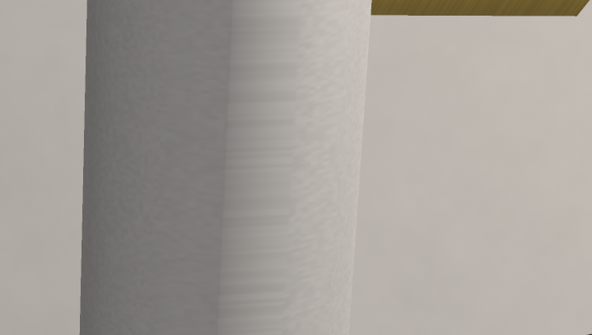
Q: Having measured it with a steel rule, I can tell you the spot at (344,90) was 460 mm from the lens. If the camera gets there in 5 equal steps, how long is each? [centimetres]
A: 9.2 cm.
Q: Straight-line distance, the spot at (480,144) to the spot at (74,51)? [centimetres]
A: Approximately 51 cm.
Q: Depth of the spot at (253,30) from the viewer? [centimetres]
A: Approximately 44.2 cm.
